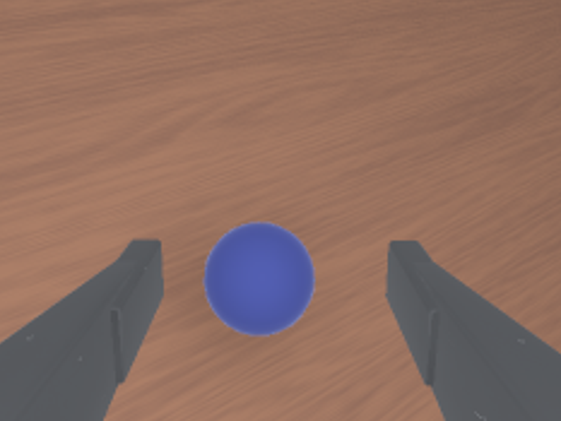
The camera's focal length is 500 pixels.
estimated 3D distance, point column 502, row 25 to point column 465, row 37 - 4.2 cm.
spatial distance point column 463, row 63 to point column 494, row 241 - 12.1 cm.
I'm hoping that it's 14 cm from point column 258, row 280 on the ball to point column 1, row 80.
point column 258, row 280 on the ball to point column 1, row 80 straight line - 14.3 cm.
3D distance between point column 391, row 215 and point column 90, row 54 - 16.7 cm.
